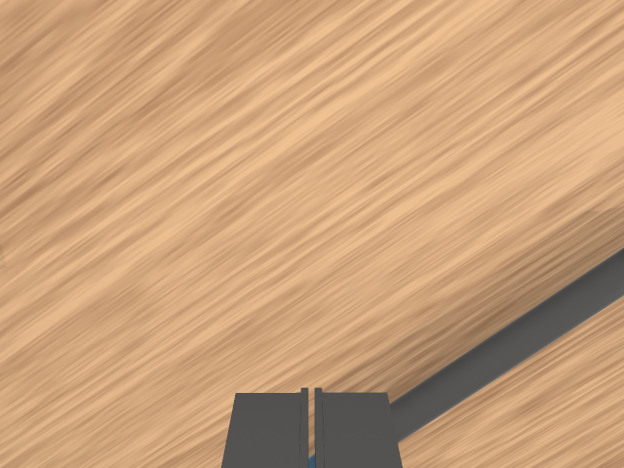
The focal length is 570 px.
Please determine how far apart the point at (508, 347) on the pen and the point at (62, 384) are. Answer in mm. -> 105 mm
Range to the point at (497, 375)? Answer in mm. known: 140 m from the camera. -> That 140 m doesn't fit this picture. I'd estimate 135 mm.
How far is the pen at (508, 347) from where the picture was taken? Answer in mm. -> 133 mm
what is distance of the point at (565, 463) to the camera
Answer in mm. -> 158 mm
